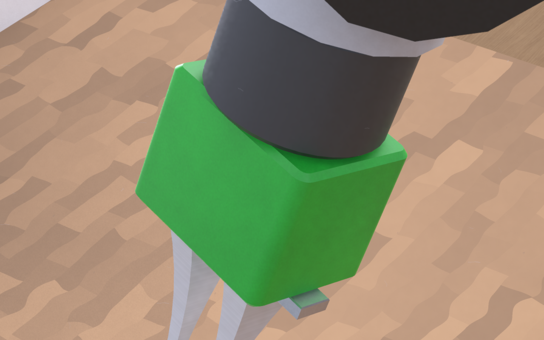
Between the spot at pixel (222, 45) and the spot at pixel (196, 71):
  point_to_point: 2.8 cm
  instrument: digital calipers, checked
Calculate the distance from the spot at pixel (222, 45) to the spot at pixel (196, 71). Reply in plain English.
Straight-line distance, the spot at pixel (222, 45) to the spot at pixel (196, 71): 2.8 cm.

